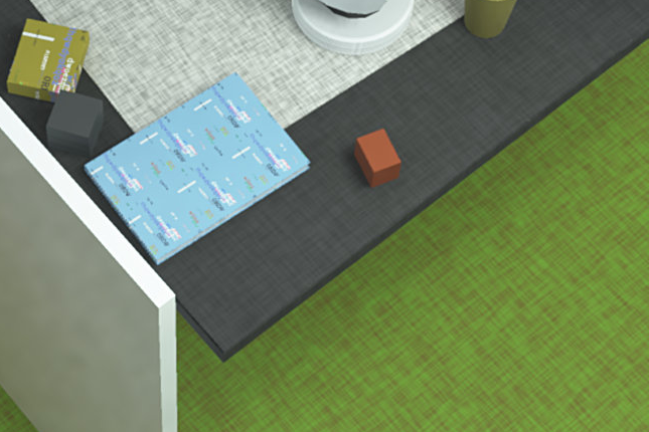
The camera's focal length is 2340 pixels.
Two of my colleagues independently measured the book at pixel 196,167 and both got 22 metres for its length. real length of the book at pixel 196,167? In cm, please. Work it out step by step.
22 metres can't be right, so I'll go by the picture.
Distance: about 255.6 cm
Endpoints: (120, 215), (273, 118)
Size in pixels = sqrt((273 - 120)^2 + (215 - 118)^2) = 181 px
True size = distance * size in pixels / focal length = 255.6 * 181 / 2340 = 19.8 cm
